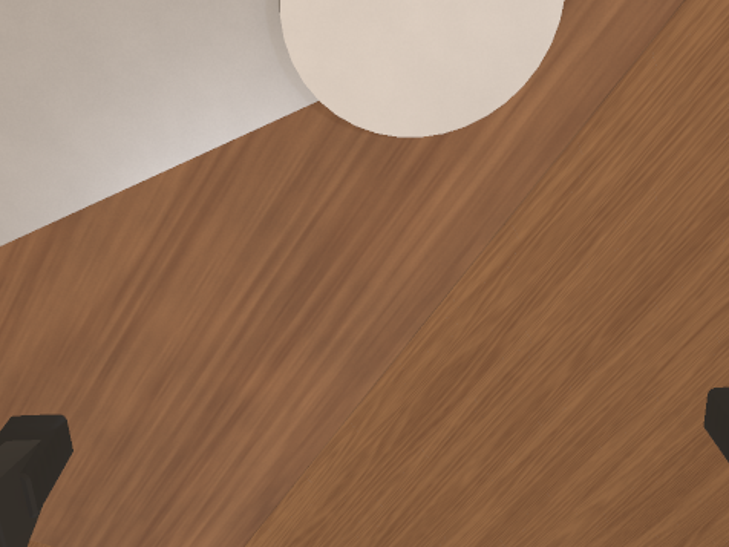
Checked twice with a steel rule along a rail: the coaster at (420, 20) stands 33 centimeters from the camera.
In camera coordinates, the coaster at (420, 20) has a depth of 33 centimeters.
